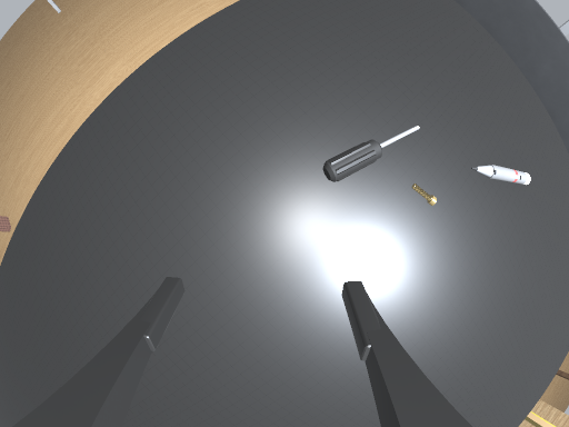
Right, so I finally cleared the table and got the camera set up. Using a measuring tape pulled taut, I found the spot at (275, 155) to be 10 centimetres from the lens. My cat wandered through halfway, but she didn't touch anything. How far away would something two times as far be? It works out to 20 centimetres.
